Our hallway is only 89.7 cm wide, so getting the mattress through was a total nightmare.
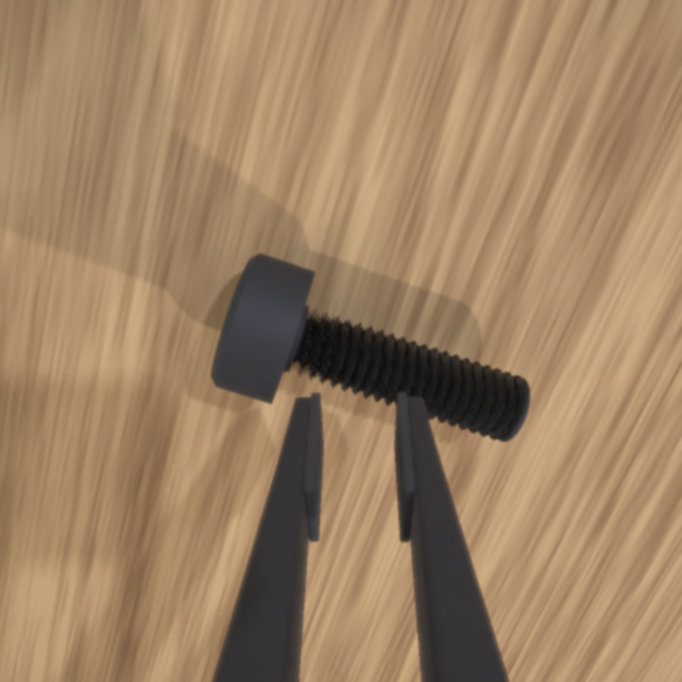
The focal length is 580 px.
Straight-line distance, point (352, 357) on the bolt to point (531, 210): 5.4 cm.
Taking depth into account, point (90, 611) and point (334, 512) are 7.9 cm apart.
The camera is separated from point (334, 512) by 15.8 cm.
